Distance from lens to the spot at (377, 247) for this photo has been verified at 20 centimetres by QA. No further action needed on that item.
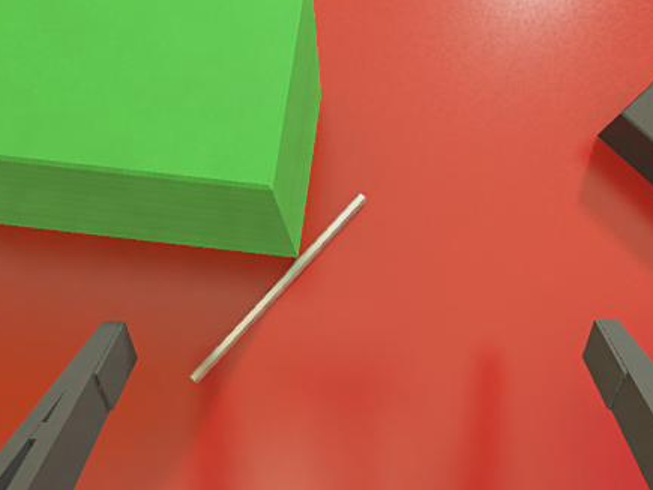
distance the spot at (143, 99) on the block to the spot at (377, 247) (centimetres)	10
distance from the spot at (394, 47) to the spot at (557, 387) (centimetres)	15.1
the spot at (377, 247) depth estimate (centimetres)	20
